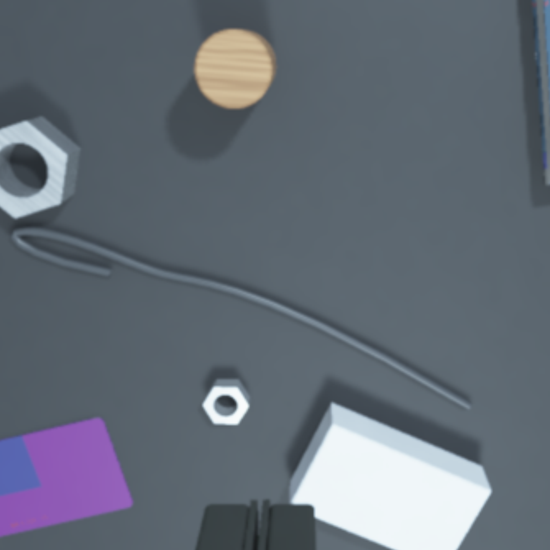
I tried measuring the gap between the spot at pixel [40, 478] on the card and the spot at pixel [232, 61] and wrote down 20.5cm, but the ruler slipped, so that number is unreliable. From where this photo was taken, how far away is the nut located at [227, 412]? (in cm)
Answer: 38.8
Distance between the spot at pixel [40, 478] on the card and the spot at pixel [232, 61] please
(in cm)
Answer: 24.6
